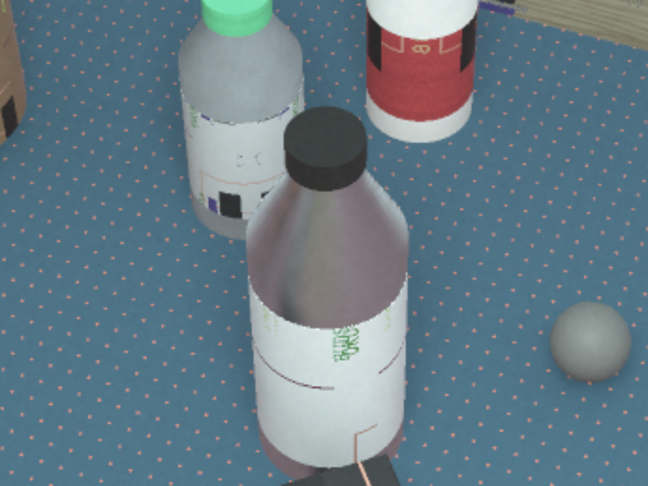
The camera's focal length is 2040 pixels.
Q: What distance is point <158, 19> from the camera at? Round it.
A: 103 cm
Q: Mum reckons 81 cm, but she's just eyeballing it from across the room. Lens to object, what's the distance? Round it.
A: 103 cm
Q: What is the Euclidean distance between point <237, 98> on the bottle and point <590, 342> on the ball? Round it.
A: 18 cm
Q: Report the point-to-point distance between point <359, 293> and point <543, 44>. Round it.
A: 30 cm
